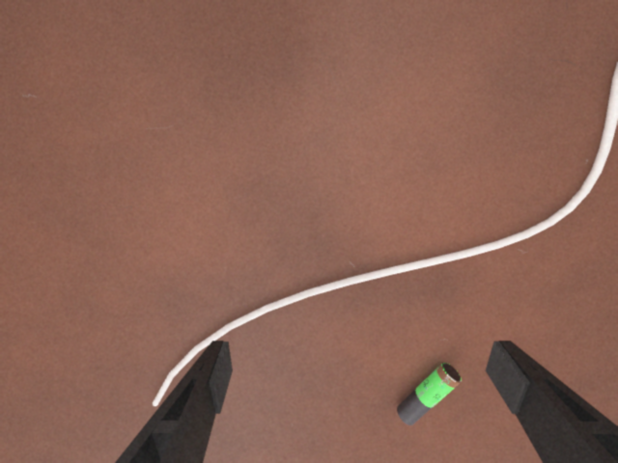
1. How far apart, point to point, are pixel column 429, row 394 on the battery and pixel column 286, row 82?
Approximately 202 millimeters
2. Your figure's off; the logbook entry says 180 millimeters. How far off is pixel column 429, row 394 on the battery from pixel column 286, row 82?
180 millimeters
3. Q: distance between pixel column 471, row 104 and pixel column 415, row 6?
Approximately 40 millimeters
